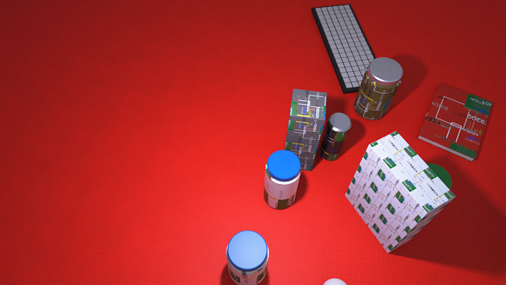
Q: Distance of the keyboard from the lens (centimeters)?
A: About 115.9 centimeters
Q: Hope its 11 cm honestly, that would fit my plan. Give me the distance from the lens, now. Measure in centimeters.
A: About 115.9 centimeters
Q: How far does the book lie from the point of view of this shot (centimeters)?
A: About 100.9 centimeters
